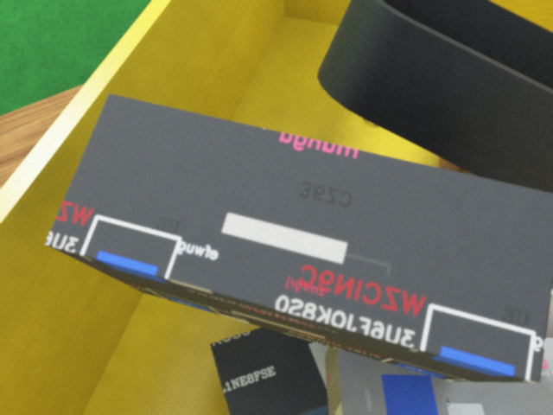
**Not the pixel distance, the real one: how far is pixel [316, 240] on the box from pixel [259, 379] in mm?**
143 millimeters.

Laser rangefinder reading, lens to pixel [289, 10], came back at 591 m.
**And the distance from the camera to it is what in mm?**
Roughly 591 millimeters. The 591 m figure must have the wrong number or unit.

